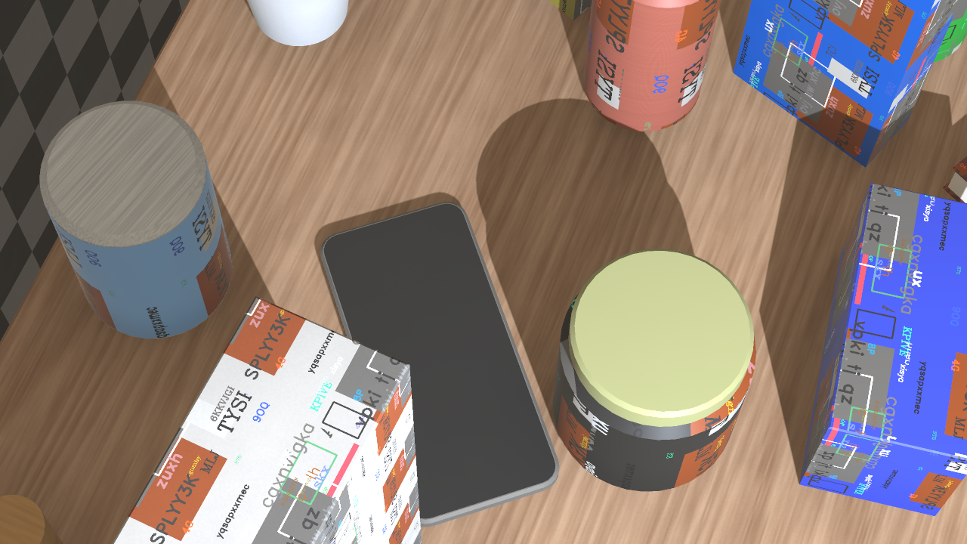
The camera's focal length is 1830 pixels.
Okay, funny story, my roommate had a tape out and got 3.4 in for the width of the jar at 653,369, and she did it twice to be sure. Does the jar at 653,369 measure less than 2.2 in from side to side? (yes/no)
No.

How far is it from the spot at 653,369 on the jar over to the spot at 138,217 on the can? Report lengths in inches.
9.3 in.

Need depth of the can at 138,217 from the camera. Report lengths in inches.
32 in.

